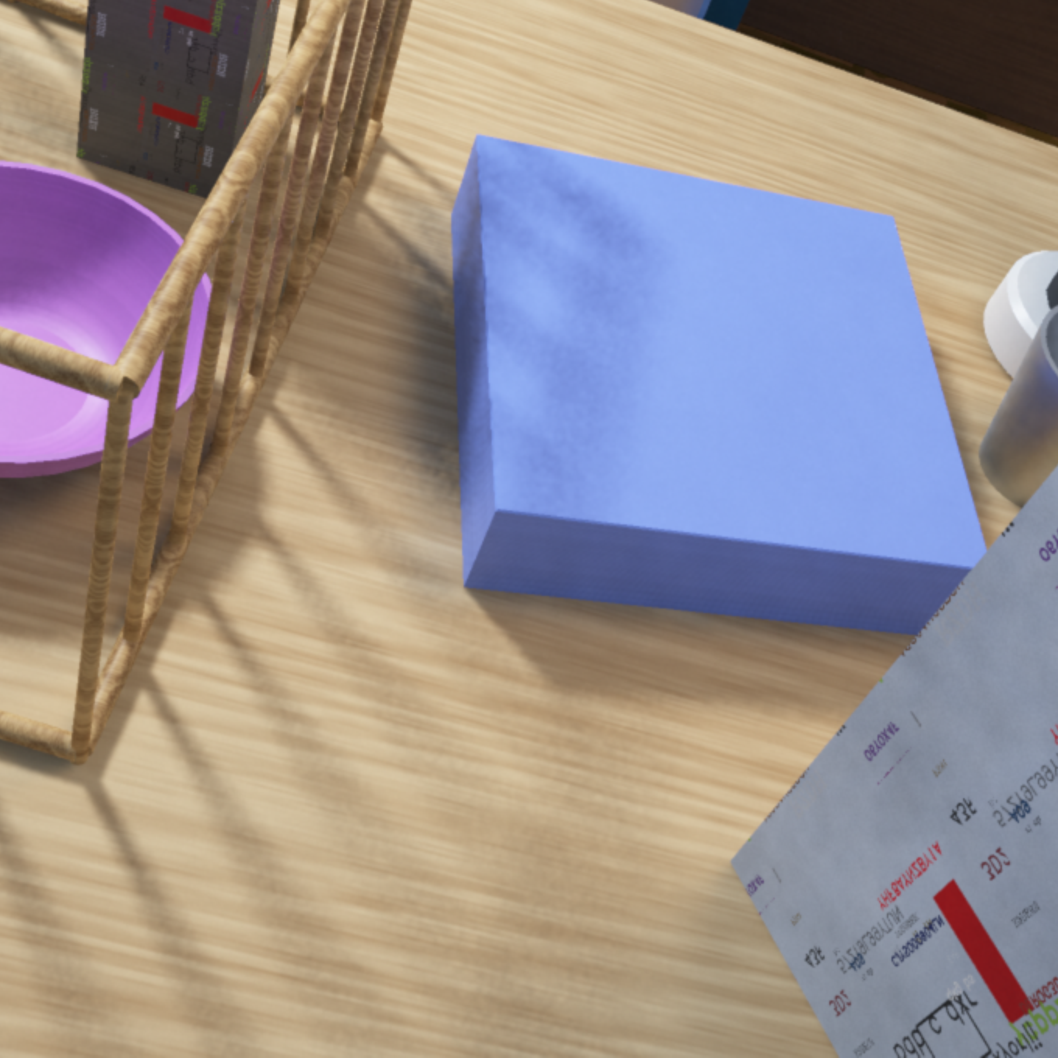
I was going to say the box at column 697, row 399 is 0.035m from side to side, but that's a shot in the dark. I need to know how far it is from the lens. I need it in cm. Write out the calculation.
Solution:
Physical size ≈ 23.0 cm
Edges: (456, 359), (947, 411)
Size in pixels = √((947 − 456)² + (411 − 359)²) = 494 px
Focal length ≈ 1590 px
Depth = focal length × physical size ÷ size in pixels = 1590 × 23.0 ÷ 494 = 74.0 cm
